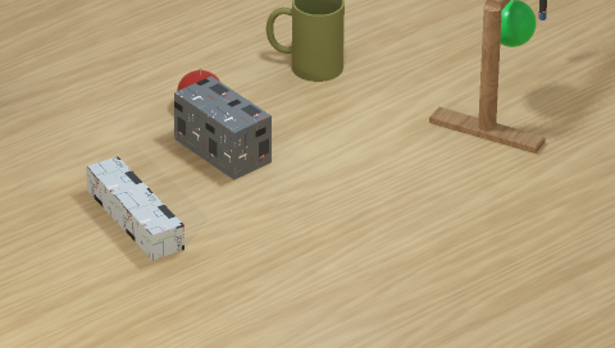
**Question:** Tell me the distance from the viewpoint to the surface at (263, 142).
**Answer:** 4.81 meters

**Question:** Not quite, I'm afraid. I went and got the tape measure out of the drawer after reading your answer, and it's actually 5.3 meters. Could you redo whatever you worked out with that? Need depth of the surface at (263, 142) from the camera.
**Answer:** 5.3 meters

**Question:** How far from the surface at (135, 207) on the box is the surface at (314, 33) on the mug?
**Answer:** 0.48 meters

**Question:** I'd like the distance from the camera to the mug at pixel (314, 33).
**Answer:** 5.47 meters

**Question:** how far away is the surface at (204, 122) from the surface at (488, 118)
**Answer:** 0.43 meters

